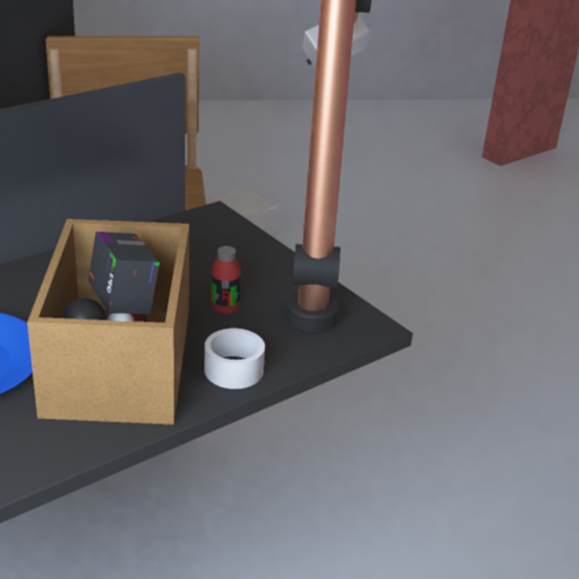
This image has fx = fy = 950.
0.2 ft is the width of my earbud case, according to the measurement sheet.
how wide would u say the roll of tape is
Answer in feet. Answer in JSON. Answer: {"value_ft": 0.3}
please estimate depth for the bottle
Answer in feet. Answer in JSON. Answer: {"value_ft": 5.3}
